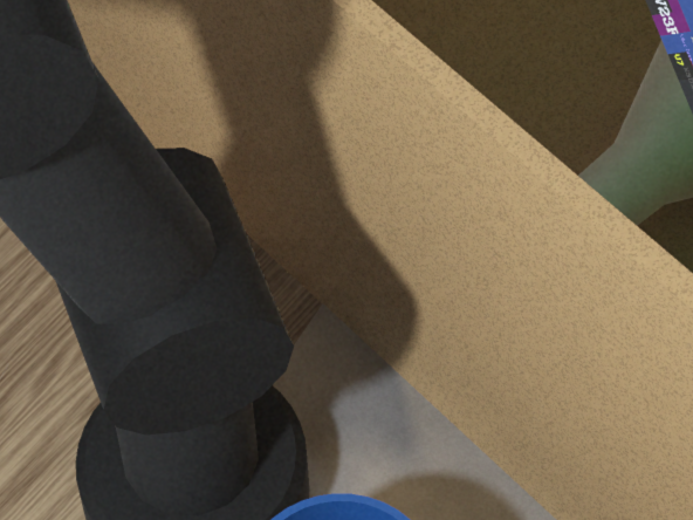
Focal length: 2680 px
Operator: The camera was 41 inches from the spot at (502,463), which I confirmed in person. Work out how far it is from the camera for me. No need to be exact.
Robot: 41 inches
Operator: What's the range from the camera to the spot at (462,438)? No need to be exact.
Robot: 41 inches
